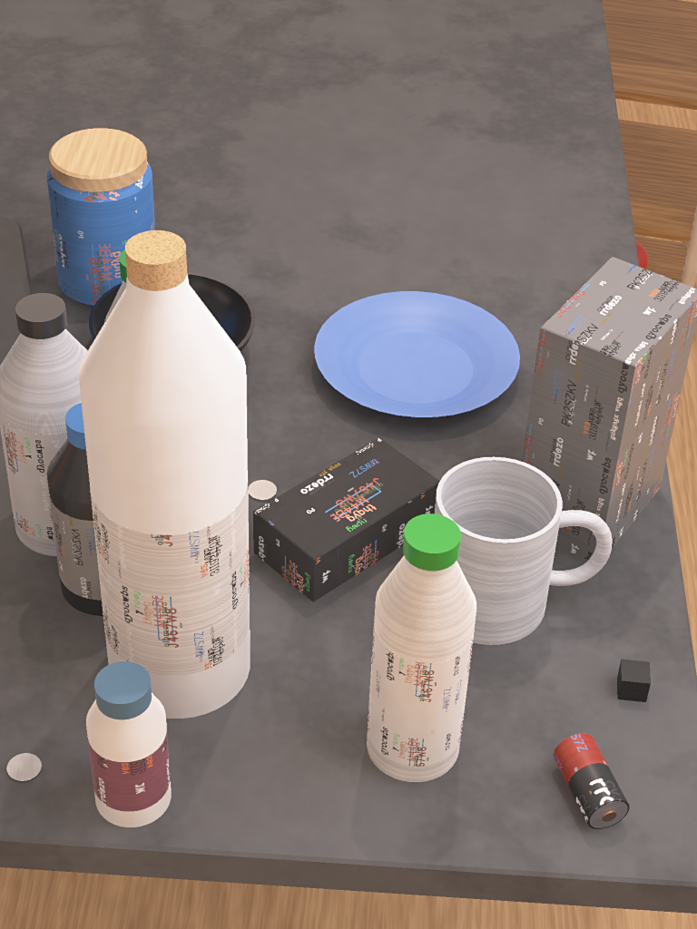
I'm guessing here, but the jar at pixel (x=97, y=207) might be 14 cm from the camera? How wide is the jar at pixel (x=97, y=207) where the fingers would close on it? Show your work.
Depth ≈ 123.5 cm
Opposite edges: (52, 221), (153, 211)
Apparent size = √((153 - 52)² + (221 - 211)²) = 101 px
Focal length ≈ 1590 px
True size = depth × apparent size / focal length = 123.5 × 101 / 1590 = 7.8 cm
